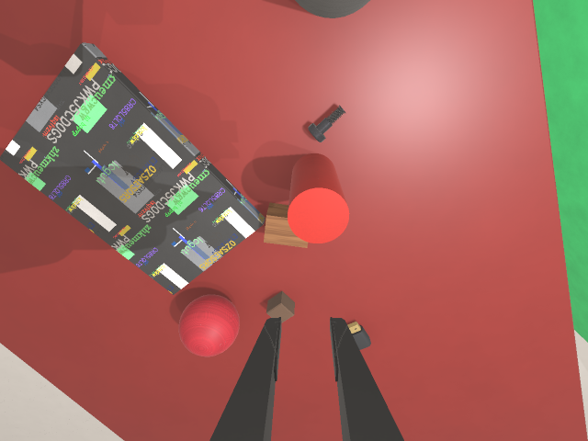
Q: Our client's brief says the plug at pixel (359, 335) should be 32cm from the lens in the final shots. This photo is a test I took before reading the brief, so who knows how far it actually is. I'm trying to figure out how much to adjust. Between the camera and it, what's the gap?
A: ~31.4cm
